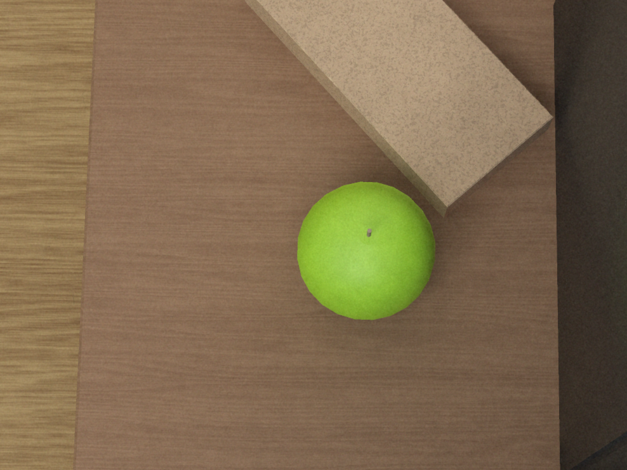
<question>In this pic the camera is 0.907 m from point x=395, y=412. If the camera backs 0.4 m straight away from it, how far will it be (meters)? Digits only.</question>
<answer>1.307</answer>
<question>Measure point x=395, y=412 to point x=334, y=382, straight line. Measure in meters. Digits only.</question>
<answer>0.038</answer>
